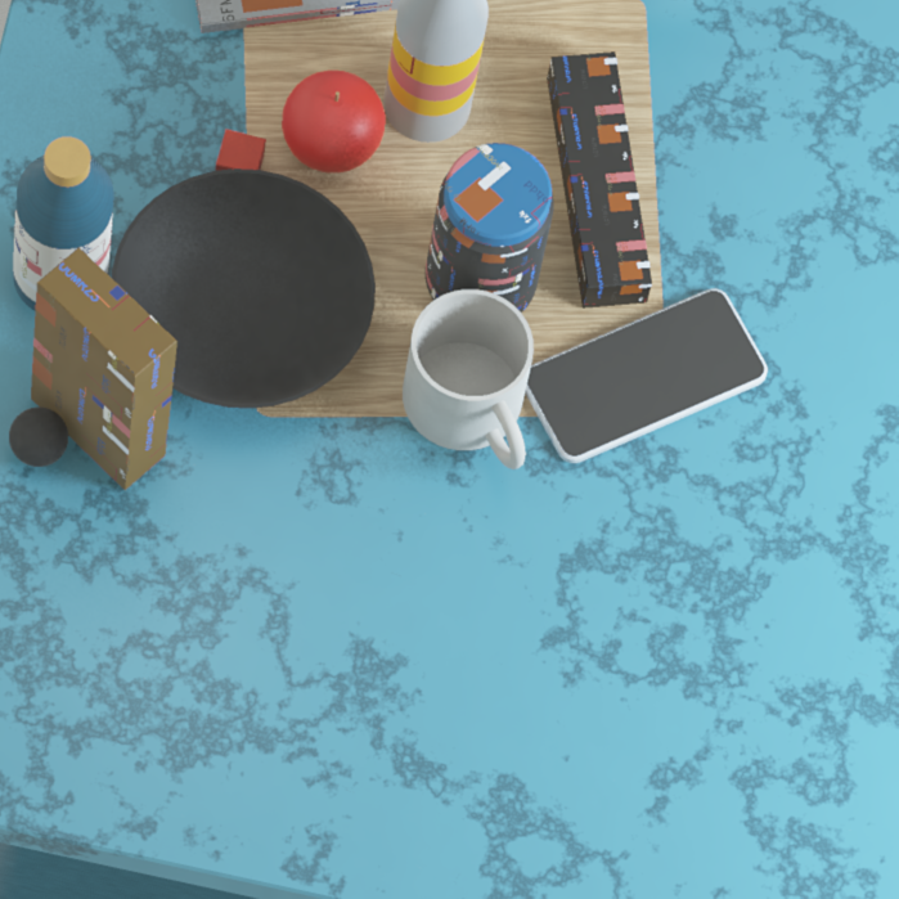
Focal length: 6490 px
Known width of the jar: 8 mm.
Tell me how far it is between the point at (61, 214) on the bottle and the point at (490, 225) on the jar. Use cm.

about 28 cm

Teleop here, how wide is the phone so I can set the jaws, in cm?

about 8 cm

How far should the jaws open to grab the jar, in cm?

8 mm can't be right. It looks like about 8 cm.

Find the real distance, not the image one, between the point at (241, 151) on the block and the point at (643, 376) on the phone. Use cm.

about 31 cm

